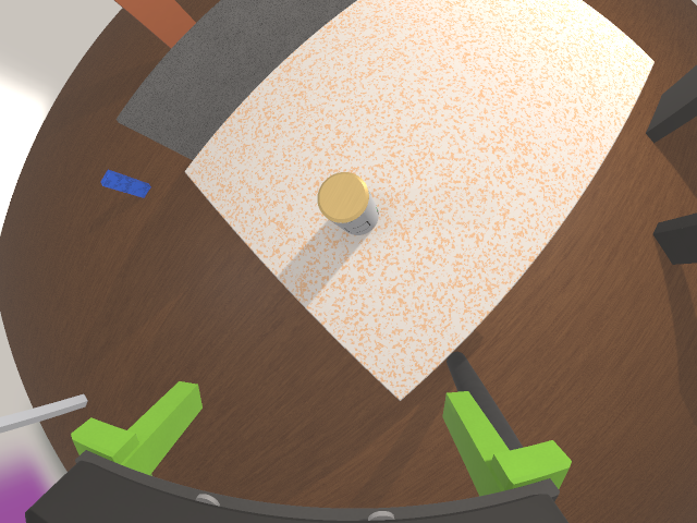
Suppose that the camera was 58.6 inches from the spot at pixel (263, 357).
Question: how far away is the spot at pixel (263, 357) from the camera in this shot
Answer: 58.6 inches.

